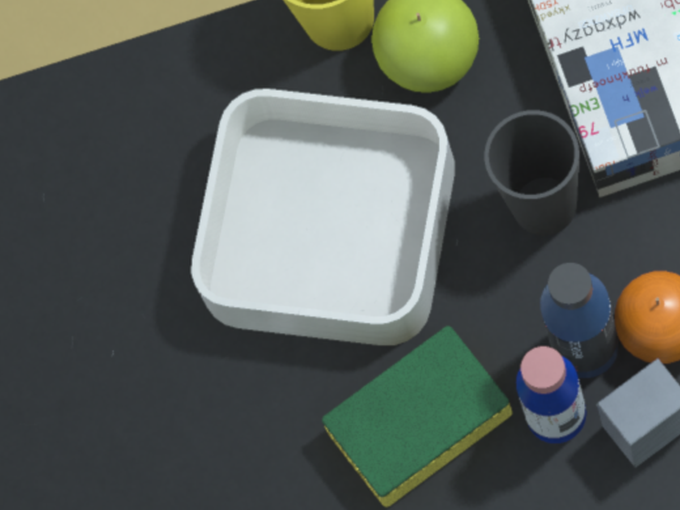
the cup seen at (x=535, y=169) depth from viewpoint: 8.8 feet.
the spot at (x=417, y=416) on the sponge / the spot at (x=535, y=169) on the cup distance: 0.7 feet.
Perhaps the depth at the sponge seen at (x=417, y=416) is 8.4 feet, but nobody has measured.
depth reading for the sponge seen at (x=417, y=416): 8.6 feet.
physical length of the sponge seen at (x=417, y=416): 0.4 feet.
